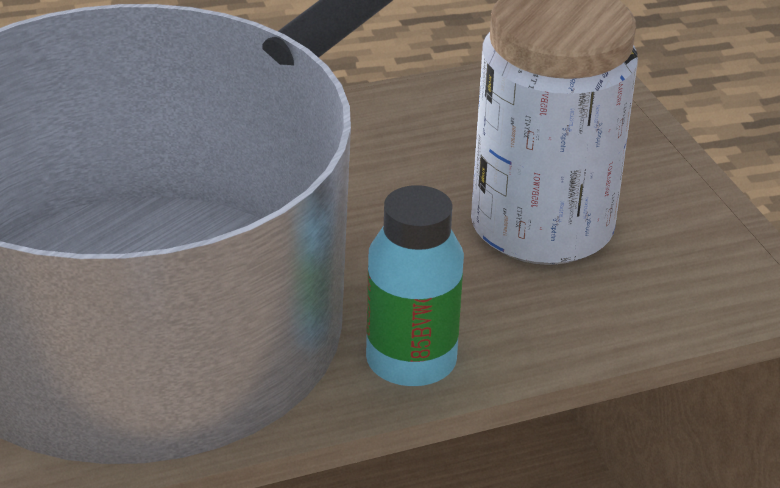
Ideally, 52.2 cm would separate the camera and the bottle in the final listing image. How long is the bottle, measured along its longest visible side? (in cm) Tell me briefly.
It's about 9.4 cm long.
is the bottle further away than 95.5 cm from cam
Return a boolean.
False
